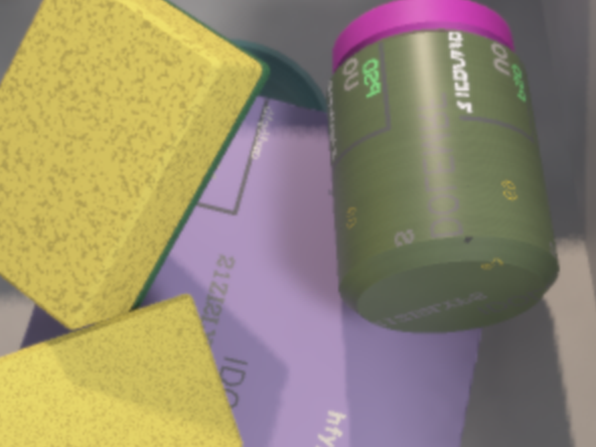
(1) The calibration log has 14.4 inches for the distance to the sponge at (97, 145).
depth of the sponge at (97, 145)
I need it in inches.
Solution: Depth: 14.4 inches.
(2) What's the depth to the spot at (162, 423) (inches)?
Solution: Depth: 15.5 inches.
